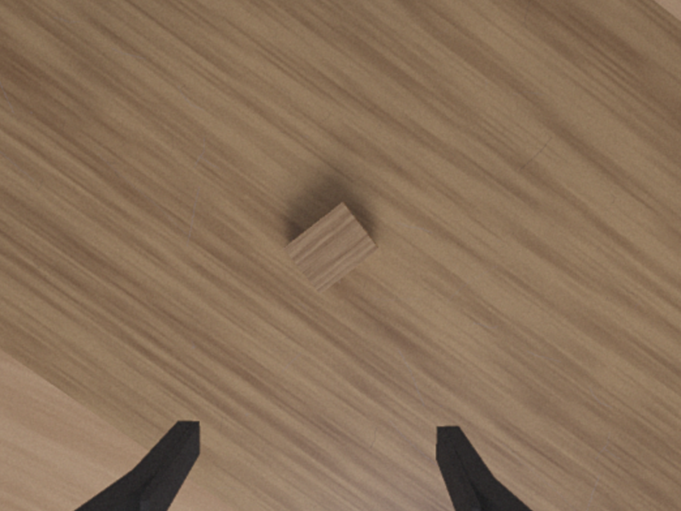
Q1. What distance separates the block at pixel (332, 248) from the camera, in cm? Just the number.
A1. 21.8

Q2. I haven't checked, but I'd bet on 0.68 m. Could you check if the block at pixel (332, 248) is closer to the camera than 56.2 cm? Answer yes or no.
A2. Yes.

